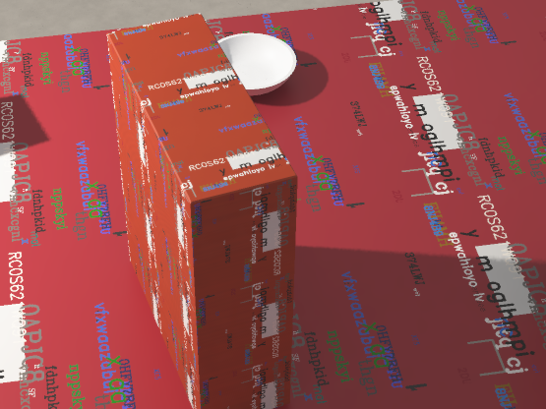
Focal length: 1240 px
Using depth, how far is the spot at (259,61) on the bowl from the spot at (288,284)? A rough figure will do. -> around 15 inches
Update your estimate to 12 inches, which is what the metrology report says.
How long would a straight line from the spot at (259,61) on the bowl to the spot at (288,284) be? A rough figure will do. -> 12 inches
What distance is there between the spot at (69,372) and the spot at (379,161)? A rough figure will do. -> around 10 inches
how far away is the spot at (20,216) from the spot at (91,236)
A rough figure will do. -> around 2 inches
